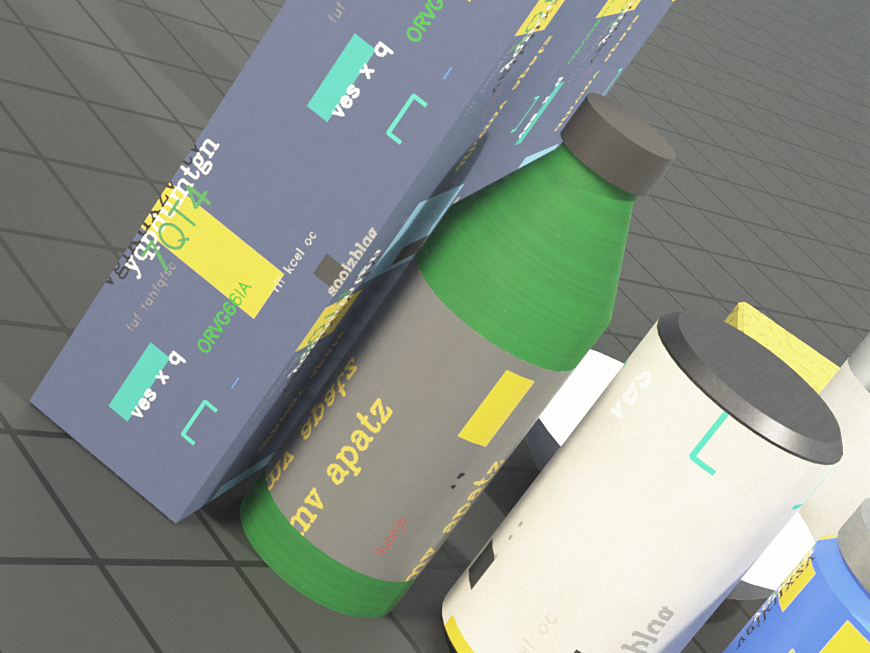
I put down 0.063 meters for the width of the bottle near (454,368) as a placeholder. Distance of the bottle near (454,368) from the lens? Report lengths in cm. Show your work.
Actual size ≈ 5.5 cm
Opposite edges: (388, 293), (543, 410)
Size in pixels = √((543 − 388)² + (410 − 293)²) = 194 px
Focal length ≈ 2060 px
Distance from the camera = focal length × actual size ÷ size in pixels = 2060 × 5.5 ÷ 194 = 58.4 cm
